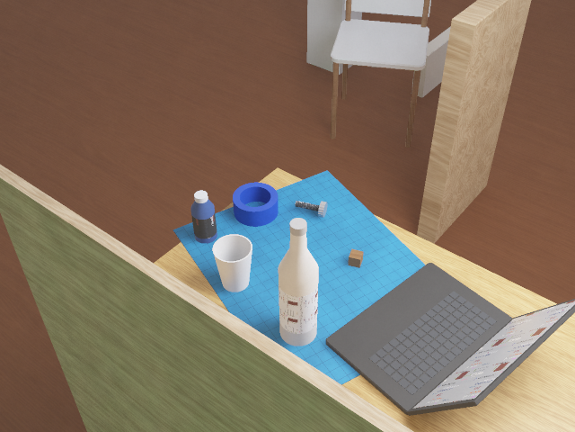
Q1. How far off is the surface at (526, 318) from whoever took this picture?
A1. About 1.32m from the camera.

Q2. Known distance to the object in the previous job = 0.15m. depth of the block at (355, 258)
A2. Estimated at 1.5m.

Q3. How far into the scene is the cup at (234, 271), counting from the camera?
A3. It's 1.41m away.

